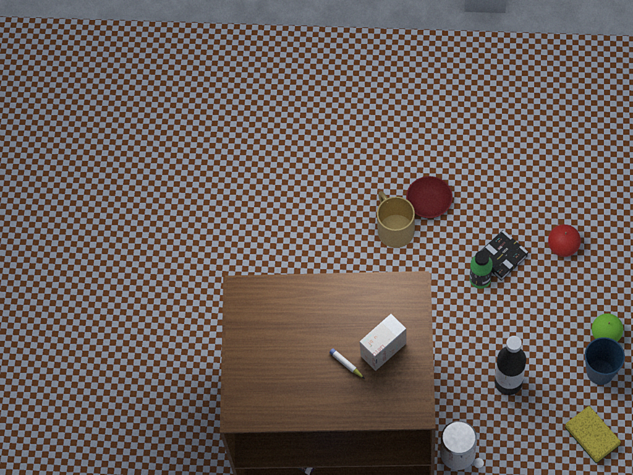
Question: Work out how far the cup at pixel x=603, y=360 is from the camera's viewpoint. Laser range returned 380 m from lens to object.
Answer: I think there's been a mix-up: it looks like 375 cm, not 380 m.

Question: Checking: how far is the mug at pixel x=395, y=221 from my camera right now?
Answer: 391 cm

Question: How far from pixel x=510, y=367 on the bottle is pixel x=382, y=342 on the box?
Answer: 46 cm

